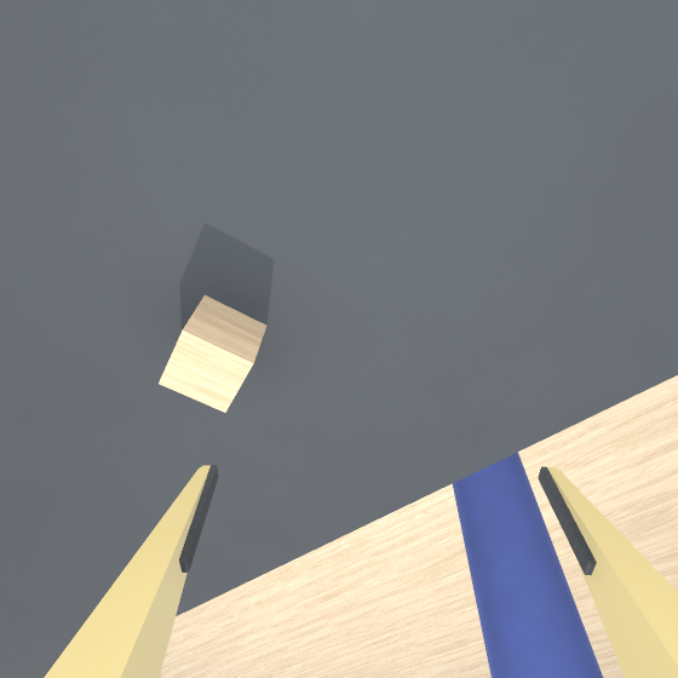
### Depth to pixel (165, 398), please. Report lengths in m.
0.251 m

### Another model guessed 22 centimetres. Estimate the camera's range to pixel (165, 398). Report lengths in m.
0.251 m

